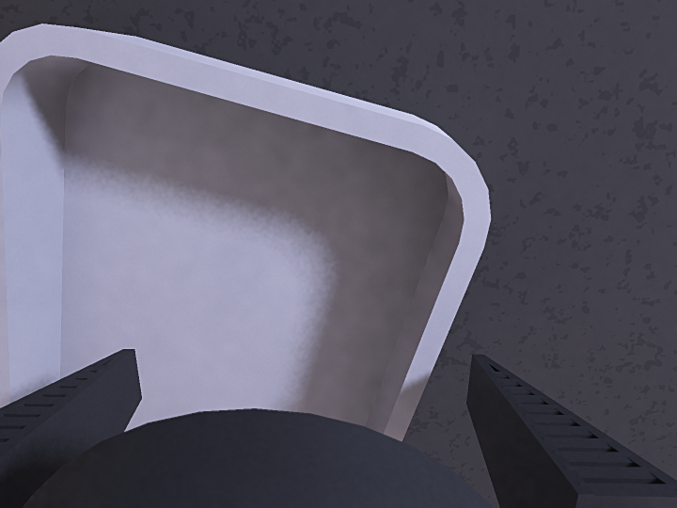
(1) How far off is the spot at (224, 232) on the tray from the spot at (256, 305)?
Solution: 2.8 cm
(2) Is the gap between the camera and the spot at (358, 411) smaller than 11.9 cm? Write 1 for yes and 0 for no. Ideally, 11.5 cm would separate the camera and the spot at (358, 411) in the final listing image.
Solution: 0
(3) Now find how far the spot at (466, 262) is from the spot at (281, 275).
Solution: 6.2 cm
